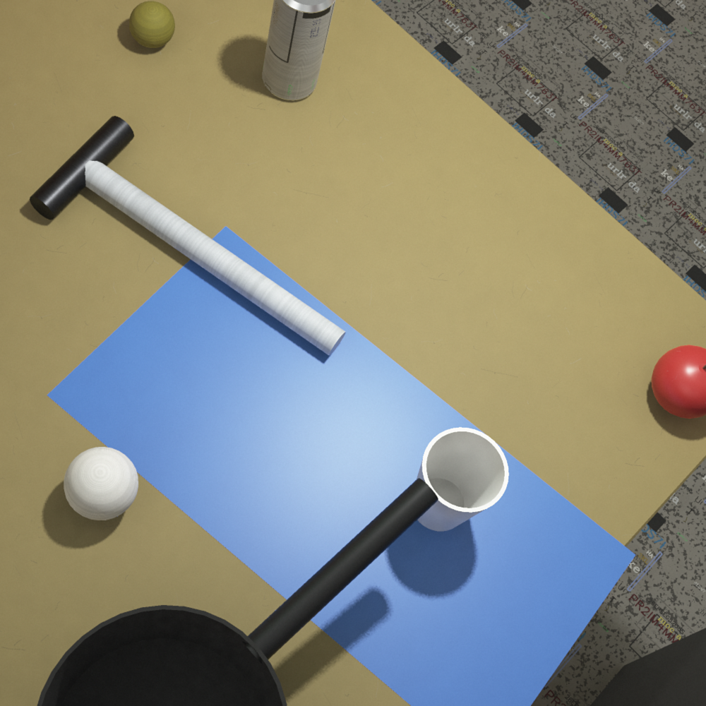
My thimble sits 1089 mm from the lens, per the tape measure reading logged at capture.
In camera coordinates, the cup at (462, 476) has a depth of 979 mm.
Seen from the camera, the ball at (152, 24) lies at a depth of 1095 mm.
